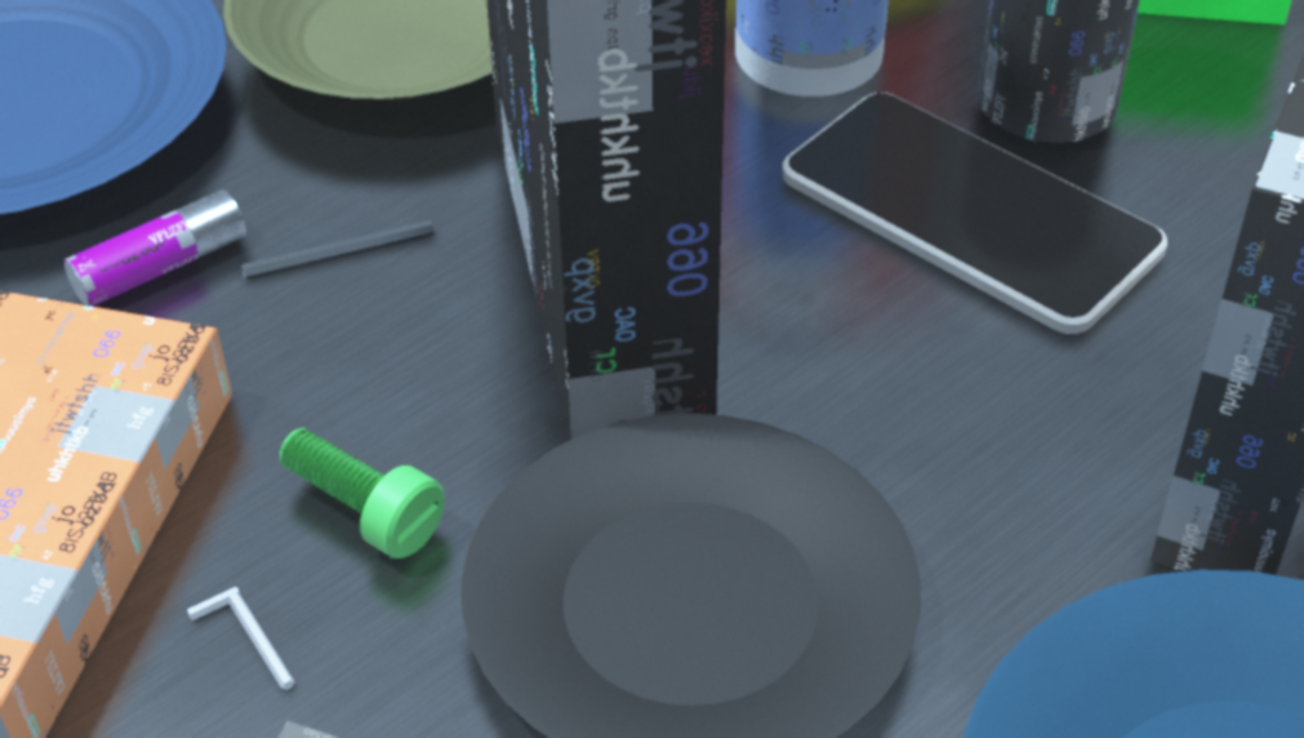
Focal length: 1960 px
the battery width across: 20mm.
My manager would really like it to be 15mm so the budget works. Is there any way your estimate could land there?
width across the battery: 20mm.
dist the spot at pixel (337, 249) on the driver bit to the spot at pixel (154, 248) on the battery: 72mm.
